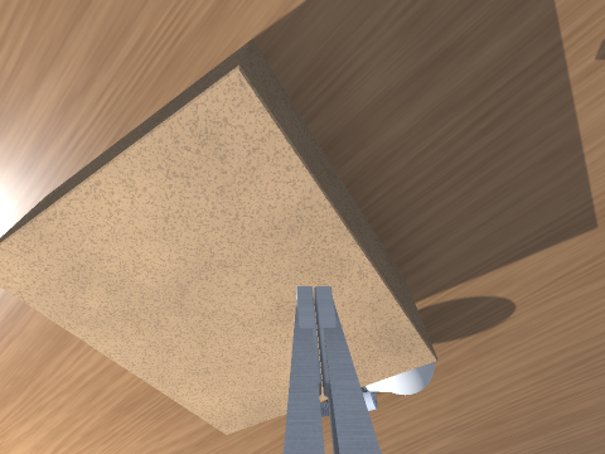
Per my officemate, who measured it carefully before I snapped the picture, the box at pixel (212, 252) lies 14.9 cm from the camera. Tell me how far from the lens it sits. The scene depth at the box at pixel (212, 252) is 14.9 cm.
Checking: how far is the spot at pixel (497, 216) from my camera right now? The camera is separated from the spot at pixel (497, 216) by 22.1 cm.
